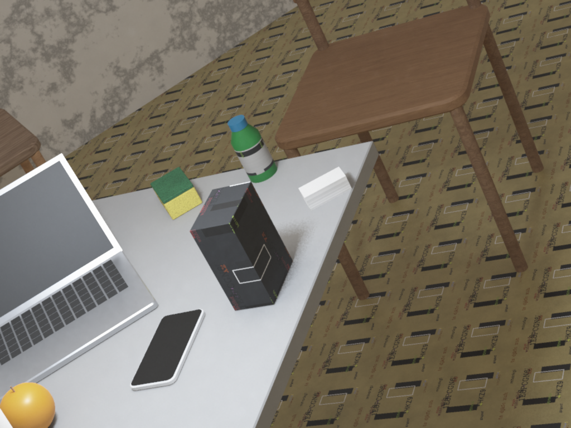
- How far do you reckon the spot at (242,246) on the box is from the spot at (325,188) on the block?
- 26 cm
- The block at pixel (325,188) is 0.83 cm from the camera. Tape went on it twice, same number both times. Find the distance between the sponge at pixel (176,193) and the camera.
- 205 cm
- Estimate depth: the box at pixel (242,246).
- 169 cm
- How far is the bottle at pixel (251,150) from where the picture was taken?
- 202 cm
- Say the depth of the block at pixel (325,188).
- 0.83 cm can't be right. It looks like about 190 cm.
